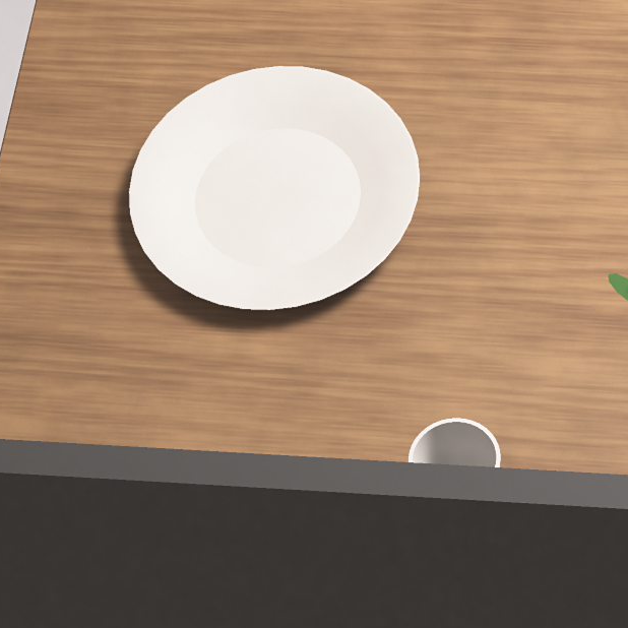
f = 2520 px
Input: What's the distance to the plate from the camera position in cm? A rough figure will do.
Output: Approximately 210 centimeters.
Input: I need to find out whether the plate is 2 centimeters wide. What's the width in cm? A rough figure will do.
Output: It measures about 24 centimeters.
